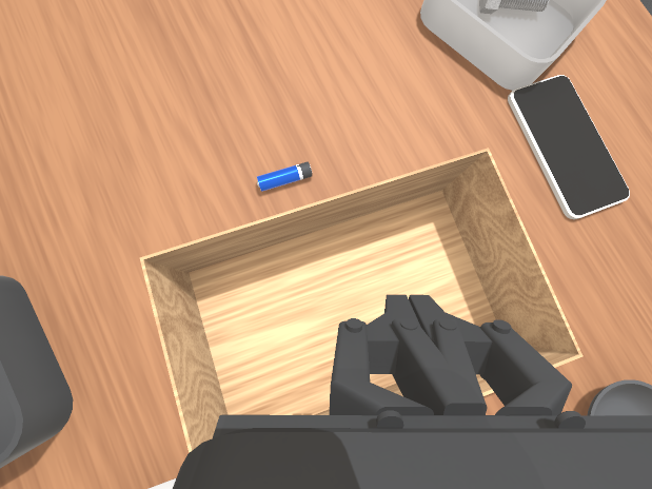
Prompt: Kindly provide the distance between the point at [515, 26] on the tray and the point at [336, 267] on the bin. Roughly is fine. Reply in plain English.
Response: Roughly 33 cm.

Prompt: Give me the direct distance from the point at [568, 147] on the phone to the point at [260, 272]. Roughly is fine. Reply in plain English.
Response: approx 32 cm

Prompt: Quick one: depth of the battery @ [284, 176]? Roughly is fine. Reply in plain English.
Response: Its depth is about 30 cm.

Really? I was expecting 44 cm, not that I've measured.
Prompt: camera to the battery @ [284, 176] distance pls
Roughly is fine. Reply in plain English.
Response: Maybe 30 cm.

